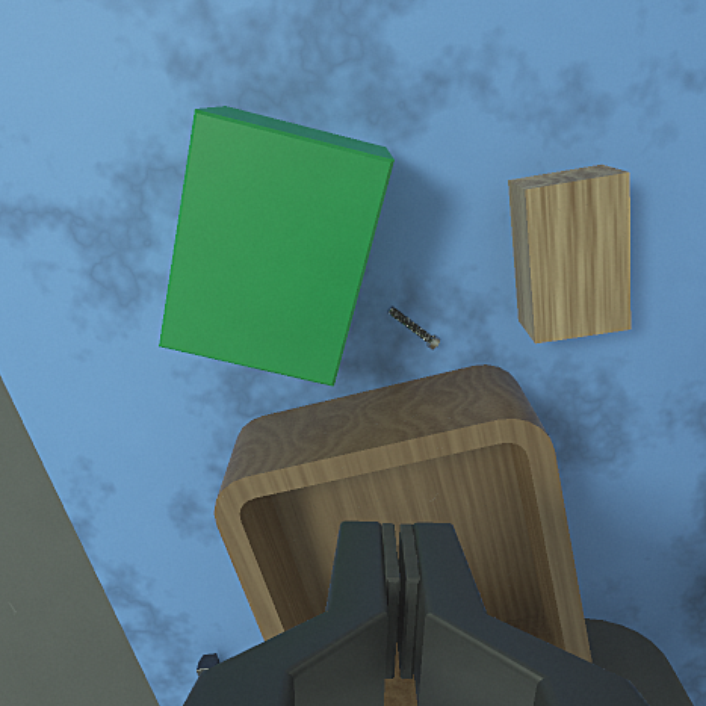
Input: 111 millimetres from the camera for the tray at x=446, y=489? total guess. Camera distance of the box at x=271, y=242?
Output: 153 millimetres
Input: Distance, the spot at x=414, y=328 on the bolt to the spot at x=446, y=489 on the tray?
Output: 62 millimetres
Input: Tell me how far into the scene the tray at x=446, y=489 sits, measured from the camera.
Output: 224 millimetres
